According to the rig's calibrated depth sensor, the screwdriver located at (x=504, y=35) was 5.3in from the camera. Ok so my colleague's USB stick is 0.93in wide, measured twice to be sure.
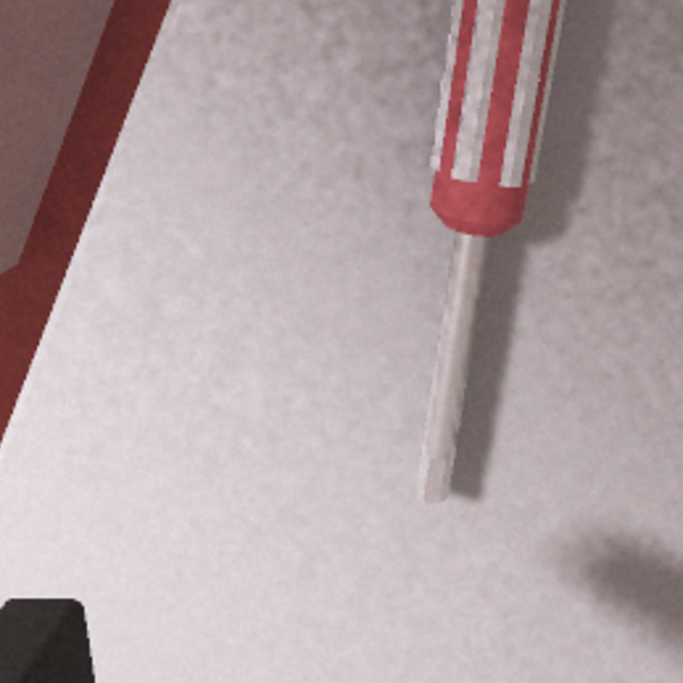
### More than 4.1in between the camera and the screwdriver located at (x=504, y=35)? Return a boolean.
True

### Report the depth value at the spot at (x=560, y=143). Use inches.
Around 6in.

